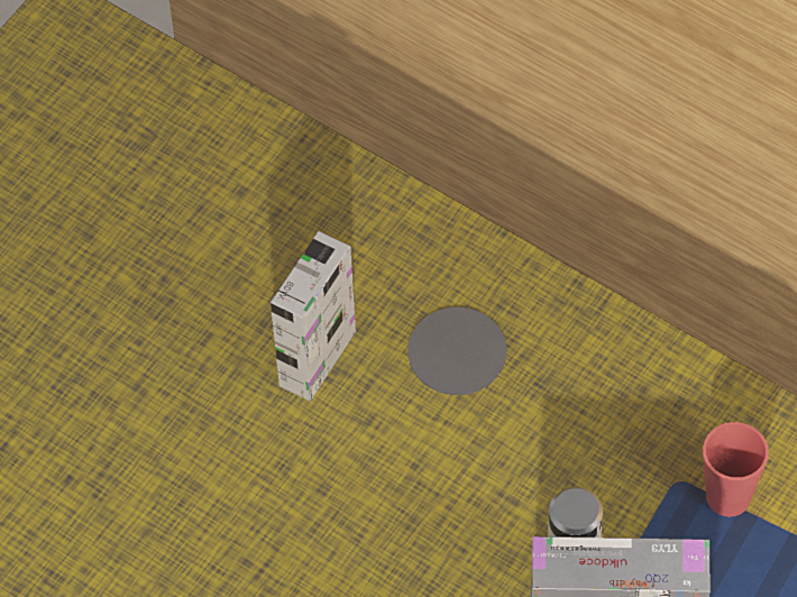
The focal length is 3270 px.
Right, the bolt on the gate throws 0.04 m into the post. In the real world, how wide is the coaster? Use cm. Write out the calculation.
Depth ≈ 345.0 cm
Edge pixels: (408, 351), (505, 351)
Span in the image = 505 − 408 = 97 px
Real span = depth × span in the image ÷ focal length = 345.0 × 97 ÷ 3270 = 10.2 cm
